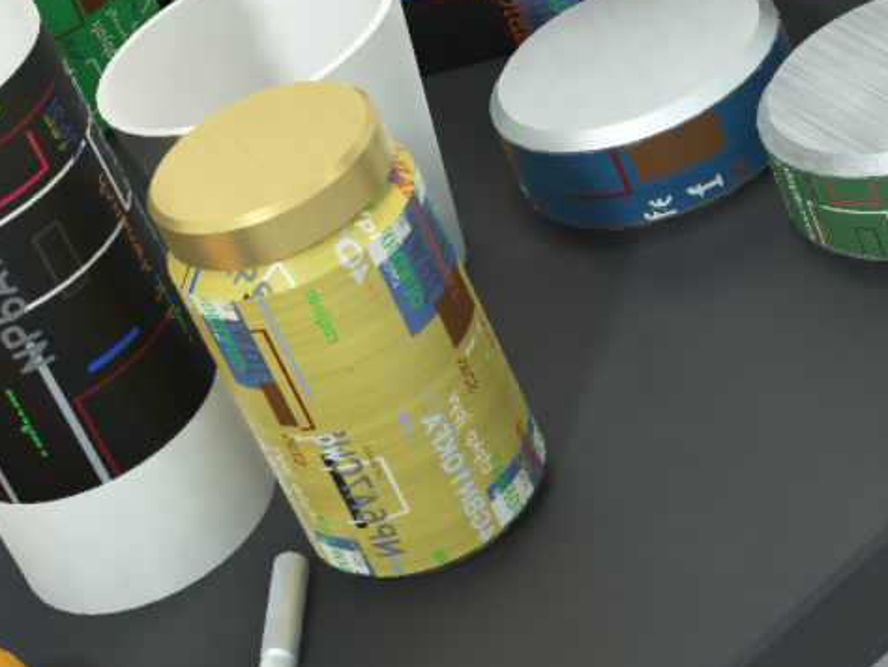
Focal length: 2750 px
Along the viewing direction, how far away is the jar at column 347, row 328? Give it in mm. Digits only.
645
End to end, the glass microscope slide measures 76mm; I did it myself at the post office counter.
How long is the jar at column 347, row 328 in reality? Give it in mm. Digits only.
125
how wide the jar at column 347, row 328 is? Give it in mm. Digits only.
63
